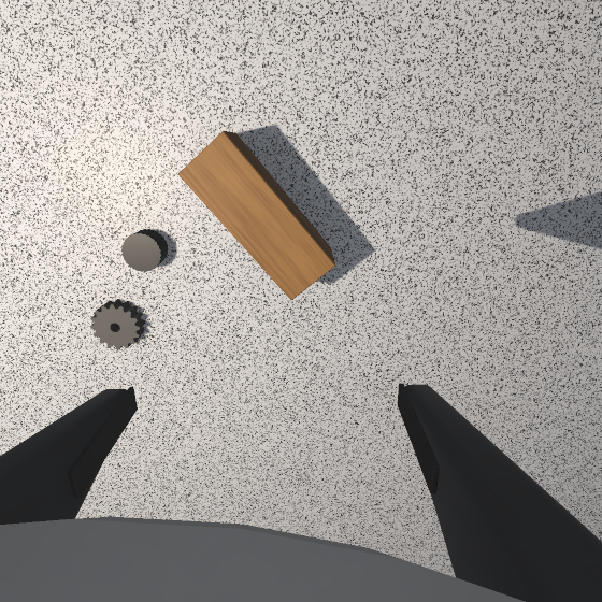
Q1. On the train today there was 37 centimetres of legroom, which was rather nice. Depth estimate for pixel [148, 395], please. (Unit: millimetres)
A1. 412 mm

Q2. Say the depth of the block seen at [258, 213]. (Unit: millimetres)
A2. 292 mm

